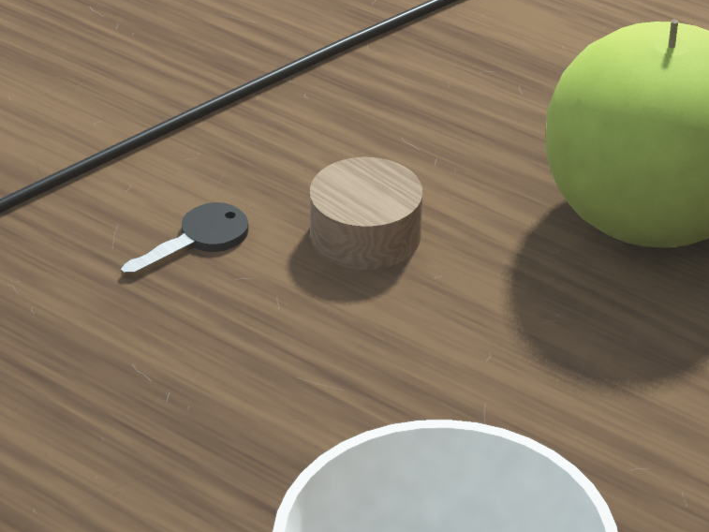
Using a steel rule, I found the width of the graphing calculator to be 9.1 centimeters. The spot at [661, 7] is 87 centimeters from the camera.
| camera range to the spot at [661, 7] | 87 centimeters. |
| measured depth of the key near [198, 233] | 74.6 centimeters. |
